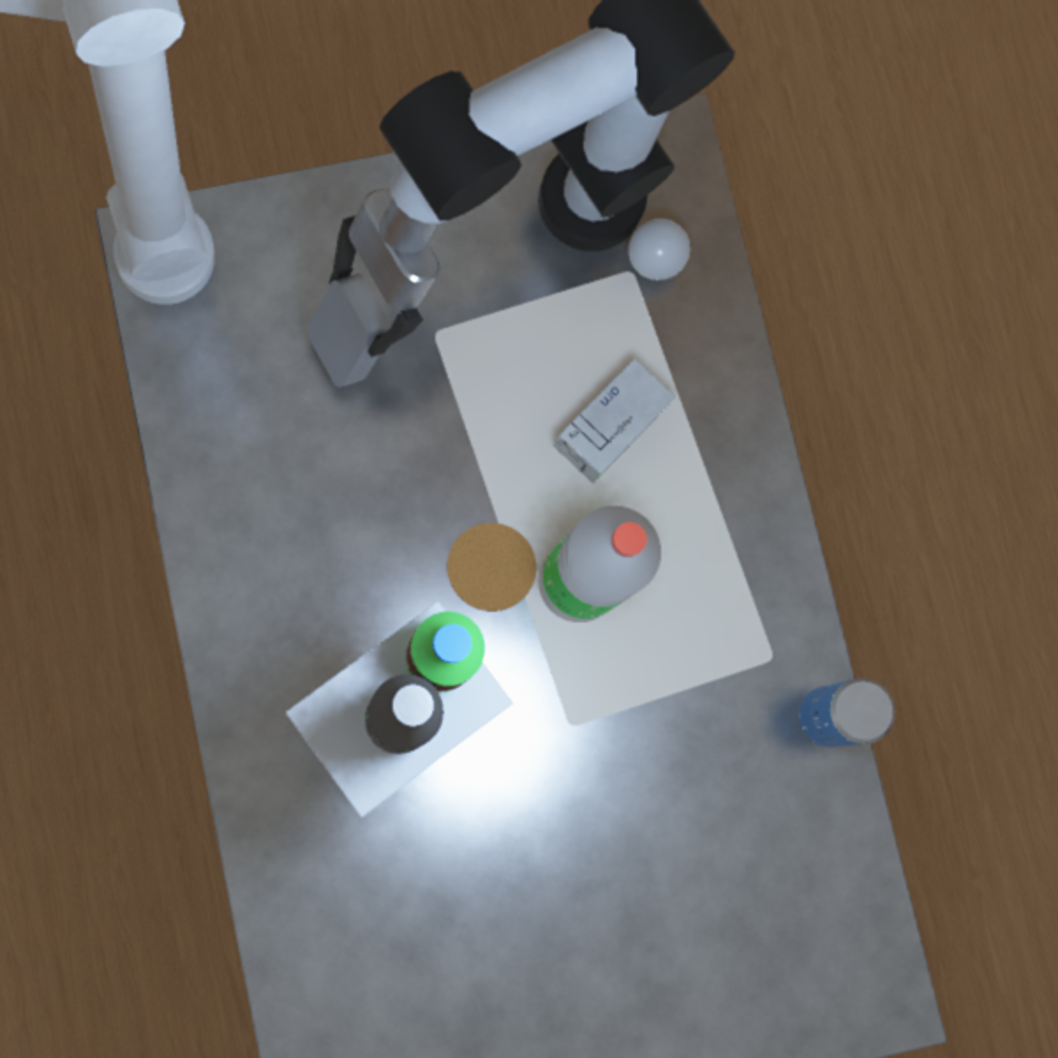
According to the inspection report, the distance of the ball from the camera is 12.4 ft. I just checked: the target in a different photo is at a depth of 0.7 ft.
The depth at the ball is 12.4 ft.
